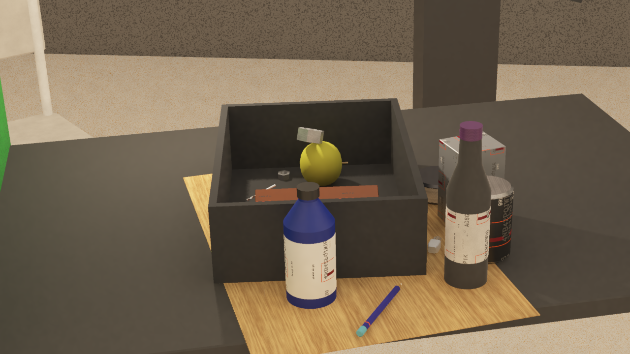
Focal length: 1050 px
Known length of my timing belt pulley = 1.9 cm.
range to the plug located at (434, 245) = 154 cm
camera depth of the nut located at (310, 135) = 171 cm
